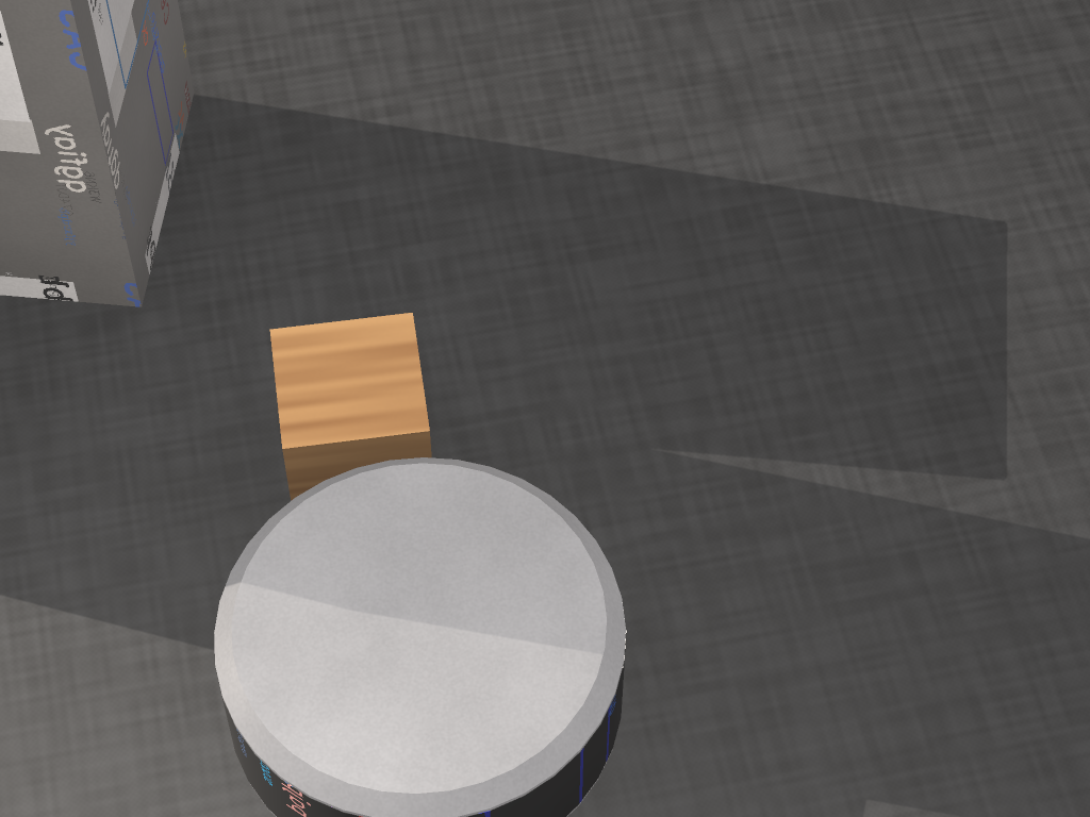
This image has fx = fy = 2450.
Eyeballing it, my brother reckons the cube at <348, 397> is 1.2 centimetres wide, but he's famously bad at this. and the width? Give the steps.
Depth ≈ 53.7 cm
Endpoints: (279, 415), (424, 394)
Size in pixels = √((424 - 279)² + (415 - 394)²) = 147 px
Actual size = depth · size in pixels / focal length = 53.7 · 147 / 2450 = 3.2 cm
